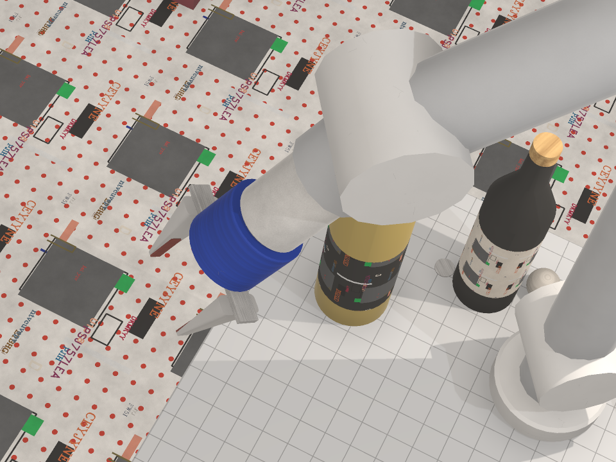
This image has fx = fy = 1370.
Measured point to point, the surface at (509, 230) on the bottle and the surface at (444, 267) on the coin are 0.6 ft apart.
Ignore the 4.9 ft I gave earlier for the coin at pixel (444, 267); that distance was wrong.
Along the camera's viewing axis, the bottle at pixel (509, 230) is 4.7 ft out.
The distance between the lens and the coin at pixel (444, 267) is 5.3 ft.
